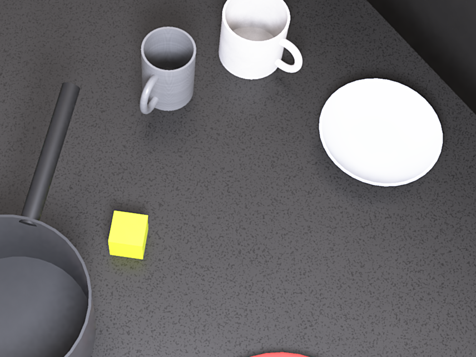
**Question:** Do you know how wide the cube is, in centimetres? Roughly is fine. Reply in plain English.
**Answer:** Something like 4 centimeters.

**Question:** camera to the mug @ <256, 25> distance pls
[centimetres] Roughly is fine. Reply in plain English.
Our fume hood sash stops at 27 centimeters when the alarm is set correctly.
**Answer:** Close to 122 centimeters.

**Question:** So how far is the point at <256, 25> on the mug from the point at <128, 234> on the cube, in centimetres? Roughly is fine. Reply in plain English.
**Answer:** Approximately 38 centimeters.

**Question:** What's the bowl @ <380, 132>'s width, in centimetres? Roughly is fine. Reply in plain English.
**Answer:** Around 16 centimeters, I'd say.

